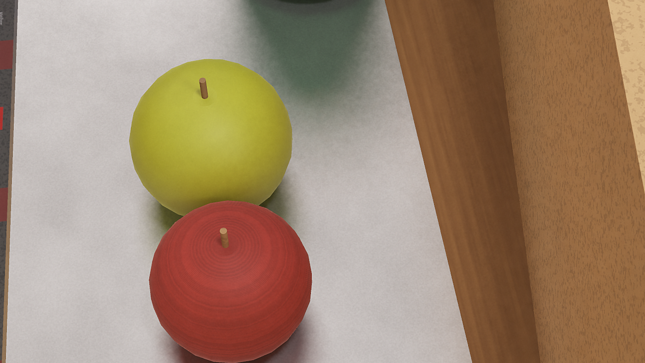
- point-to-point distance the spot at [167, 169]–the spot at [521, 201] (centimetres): 14.6
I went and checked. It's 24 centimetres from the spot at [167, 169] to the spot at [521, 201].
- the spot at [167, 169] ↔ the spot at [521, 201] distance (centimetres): 24
